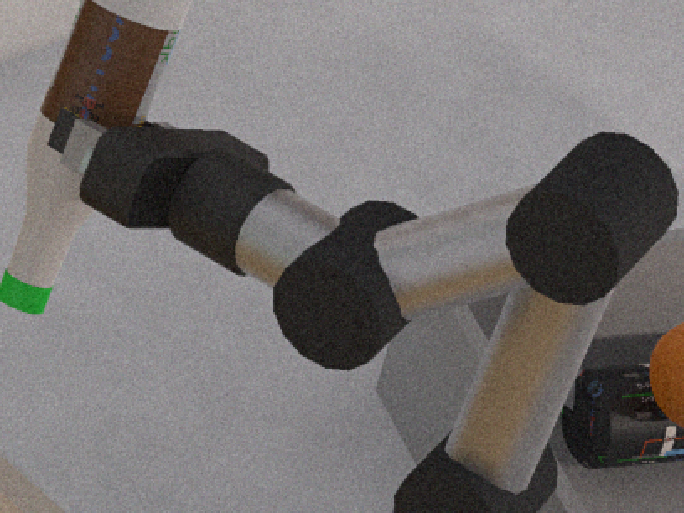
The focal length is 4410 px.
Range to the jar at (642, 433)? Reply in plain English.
Measured from the camera, the jar at (642, 433) is 2.83 meters away.

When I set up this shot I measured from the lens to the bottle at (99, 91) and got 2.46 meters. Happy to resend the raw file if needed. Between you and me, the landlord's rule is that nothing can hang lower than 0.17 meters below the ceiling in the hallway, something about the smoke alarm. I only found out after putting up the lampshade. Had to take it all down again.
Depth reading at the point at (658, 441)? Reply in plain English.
Seen from the camera, the point at (658, 441) lies at a depth of 2.73 meters.

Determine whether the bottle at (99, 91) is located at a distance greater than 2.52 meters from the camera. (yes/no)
no

